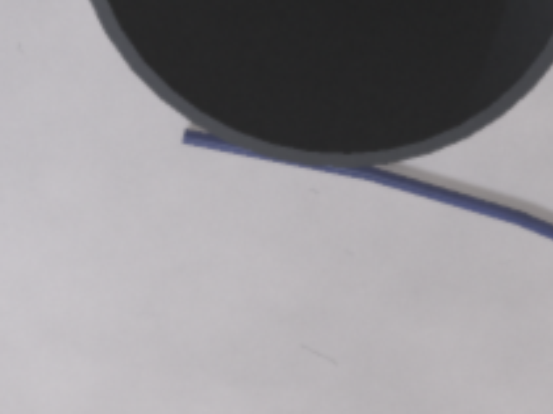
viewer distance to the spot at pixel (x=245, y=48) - 21 cm
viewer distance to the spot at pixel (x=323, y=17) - 23 cm
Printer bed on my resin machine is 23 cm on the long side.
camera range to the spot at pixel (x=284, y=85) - 21 cm
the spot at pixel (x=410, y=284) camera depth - 36 cm
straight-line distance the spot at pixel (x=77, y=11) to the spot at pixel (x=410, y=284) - 14 cm
